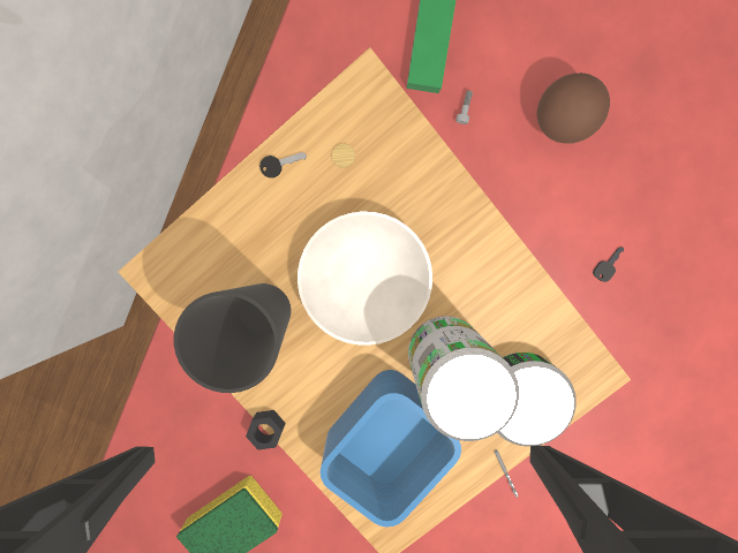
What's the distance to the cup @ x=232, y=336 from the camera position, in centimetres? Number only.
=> 37.8
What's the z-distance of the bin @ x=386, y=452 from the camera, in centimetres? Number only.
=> 42.8
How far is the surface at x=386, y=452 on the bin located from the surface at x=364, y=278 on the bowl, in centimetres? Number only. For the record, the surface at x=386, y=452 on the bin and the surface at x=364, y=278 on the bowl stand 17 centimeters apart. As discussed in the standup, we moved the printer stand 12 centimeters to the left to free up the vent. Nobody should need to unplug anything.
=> 17
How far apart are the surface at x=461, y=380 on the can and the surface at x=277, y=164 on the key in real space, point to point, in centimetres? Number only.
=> 23.4
